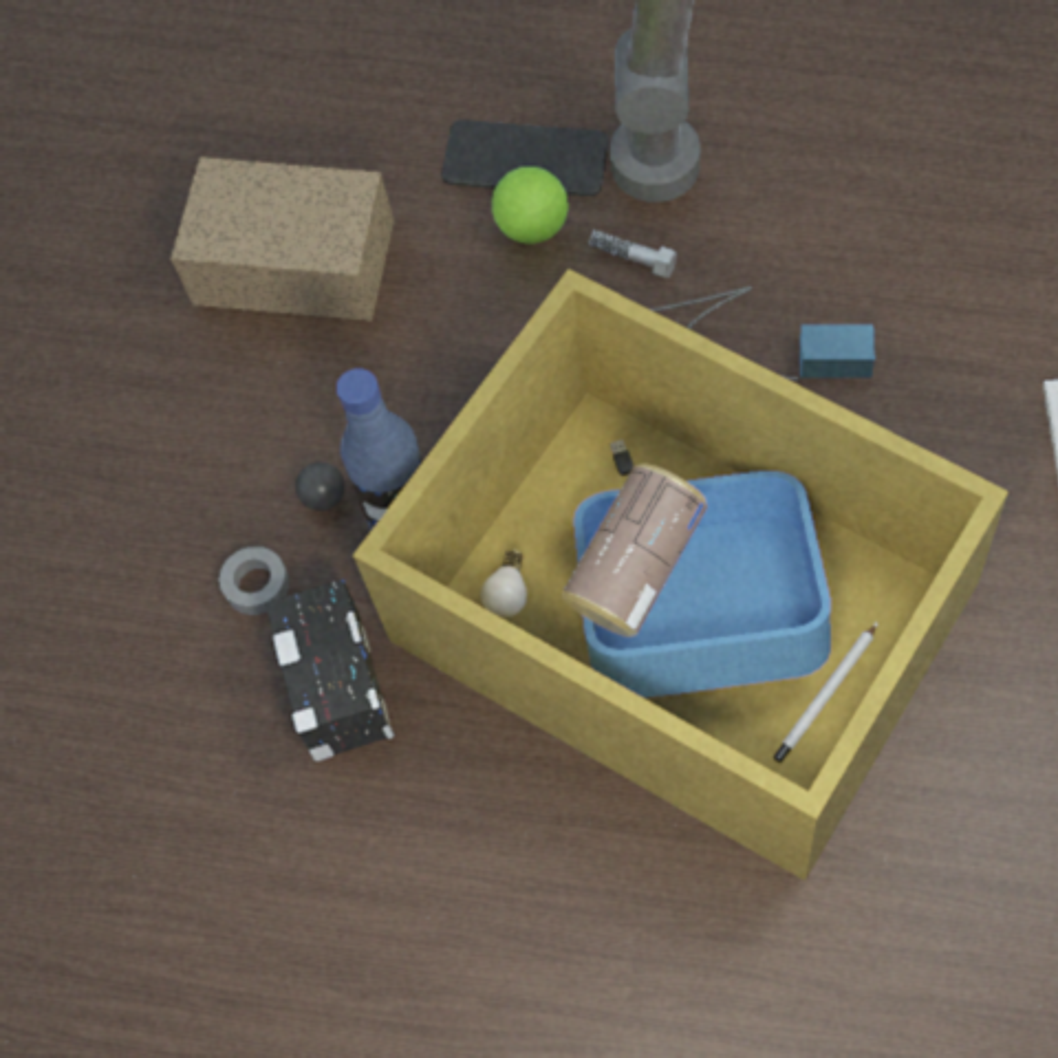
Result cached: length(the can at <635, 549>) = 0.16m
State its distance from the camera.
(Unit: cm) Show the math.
True span = 16.0 cm, as given
Opposite edges: (595, 620), (675, 477)
Span in the image = √((675 - 595)² + (620 - 477)²) = 164 px
Focal length ≈ 1790 px
Depth = focal length · true span / span in the image = 1790 · 16.0 / 164 = 174.6 cm
